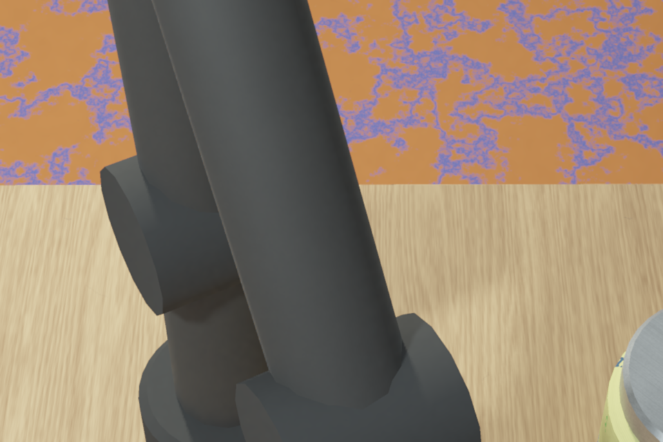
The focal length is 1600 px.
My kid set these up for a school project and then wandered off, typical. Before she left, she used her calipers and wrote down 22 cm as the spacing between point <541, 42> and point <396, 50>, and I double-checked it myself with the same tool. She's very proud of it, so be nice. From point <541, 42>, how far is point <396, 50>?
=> It comes to 22 cm.
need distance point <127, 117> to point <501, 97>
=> Straight line: 54.4 cm.
